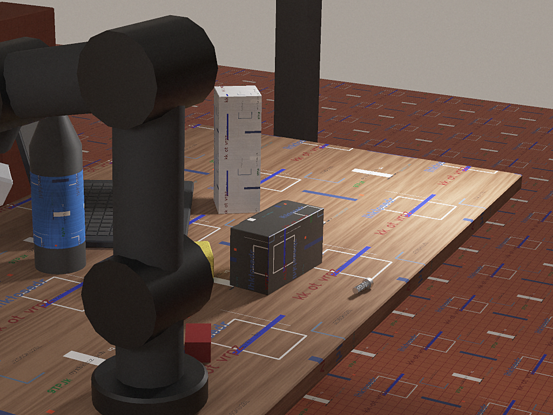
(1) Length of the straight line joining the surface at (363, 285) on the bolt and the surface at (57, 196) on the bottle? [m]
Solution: 0.46
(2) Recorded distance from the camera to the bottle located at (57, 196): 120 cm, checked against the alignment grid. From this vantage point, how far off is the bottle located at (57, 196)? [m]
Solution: 1.2
